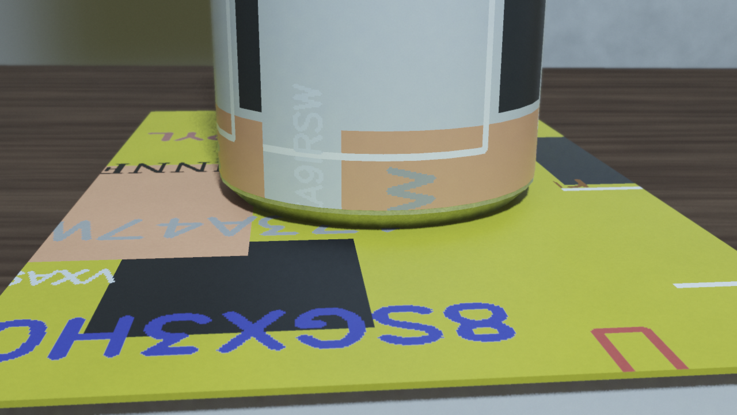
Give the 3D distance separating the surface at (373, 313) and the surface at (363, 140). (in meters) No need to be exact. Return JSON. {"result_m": 0.04}
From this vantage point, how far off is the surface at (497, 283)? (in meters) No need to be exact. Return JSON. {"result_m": 0.14}
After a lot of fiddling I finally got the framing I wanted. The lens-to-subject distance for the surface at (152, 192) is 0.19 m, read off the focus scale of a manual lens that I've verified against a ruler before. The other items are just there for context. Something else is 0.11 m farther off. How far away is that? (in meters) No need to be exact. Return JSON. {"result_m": 0.3}
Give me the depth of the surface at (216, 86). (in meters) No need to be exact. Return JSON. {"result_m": 0.18}
